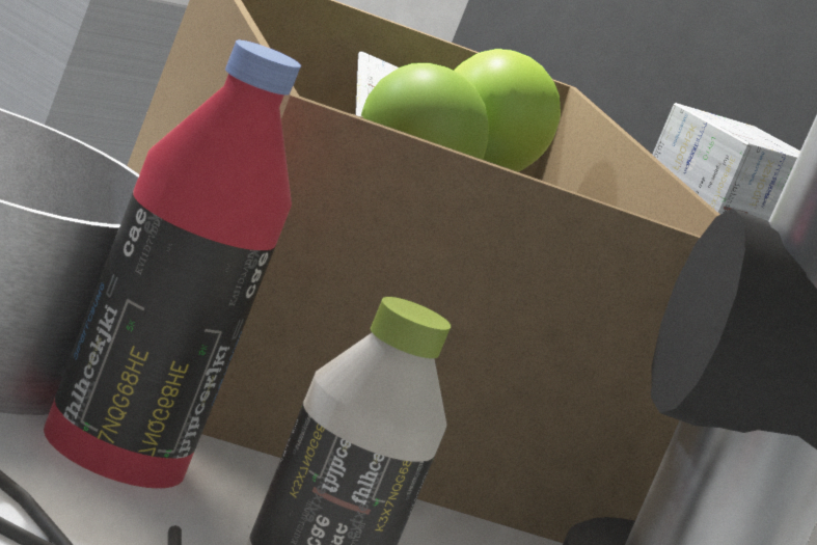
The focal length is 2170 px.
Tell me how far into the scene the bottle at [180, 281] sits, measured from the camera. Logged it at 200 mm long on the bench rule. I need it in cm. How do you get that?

Actual span ≈ 20.0 cm (from the question)
Edges: (105, 477), (269, 48)
Apparent span = √((269 - 105)² + (477 - 48)²) = 459 px
Distance from the camera = focal length × actual span / apparent span = 2170 × 20.0 / 459 = 94.6 cm
